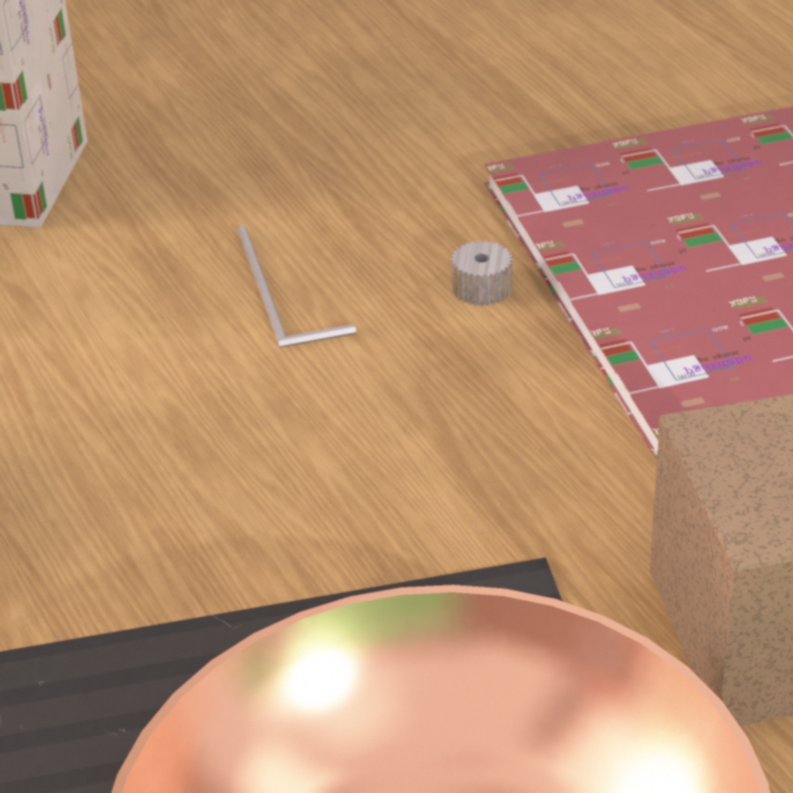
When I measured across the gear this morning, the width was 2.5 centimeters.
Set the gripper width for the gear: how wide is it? 2.5 centimeters
